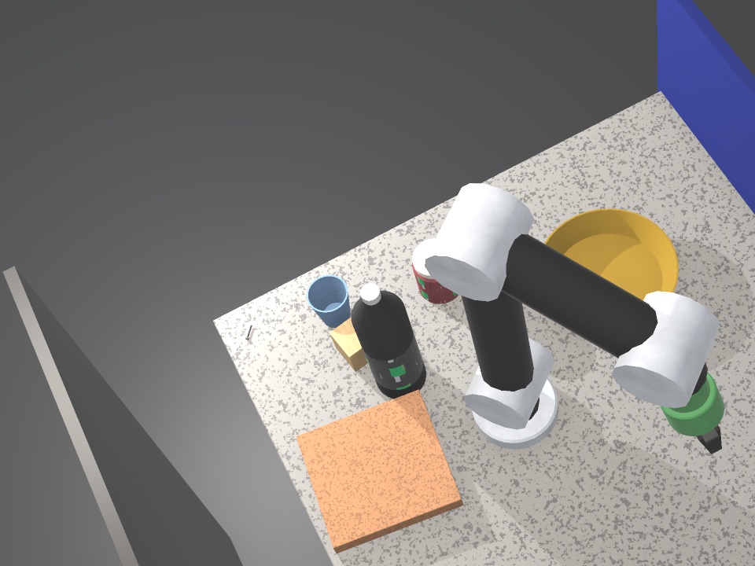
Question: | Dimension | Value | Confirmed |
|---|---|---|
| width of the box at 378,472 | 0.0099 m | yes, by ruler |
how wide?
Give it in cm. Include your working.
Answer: 0.0099 m can't be right, so I'll go by the picture.
Depth ≈ 243.4 cm
Edge pixels: (315, 495), (441, 447)
Size in the image = √((441 - 315)² + (495 - 447)²) = 135 px
Focal length ≈ 1480 px
Actual size = depth · size in the image / focal length = 243.4 · 135 / 1480 = 22.2 cm
